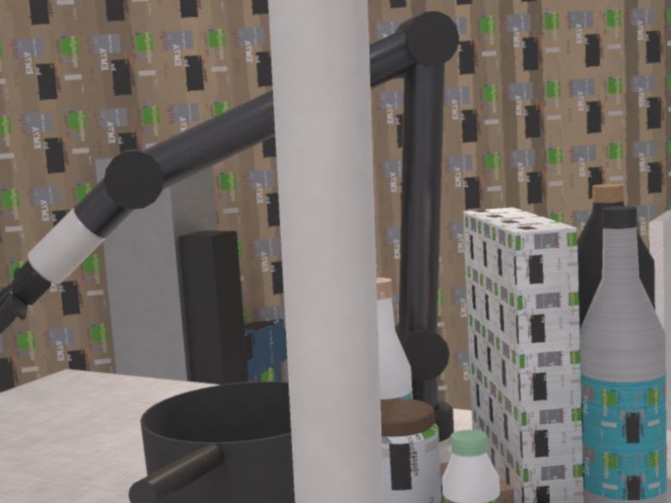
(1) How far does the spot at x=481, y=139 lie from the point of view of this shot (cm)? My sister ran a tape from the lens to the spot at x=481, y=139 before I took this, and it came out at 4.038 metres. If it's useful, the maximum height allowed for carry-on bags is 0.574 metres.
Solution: 403.8
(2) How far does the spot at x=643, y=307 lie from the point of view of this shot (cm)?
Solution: 101.6
